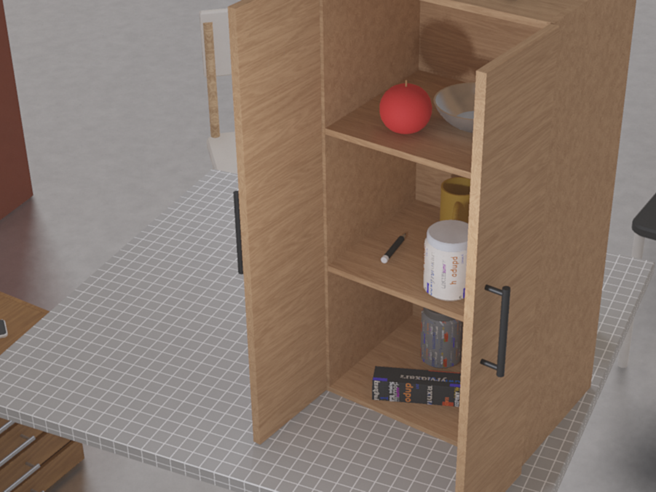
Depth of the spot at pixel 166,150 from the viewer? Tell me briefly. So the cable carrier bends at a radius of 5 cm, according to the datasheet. It's about 470 cm away.
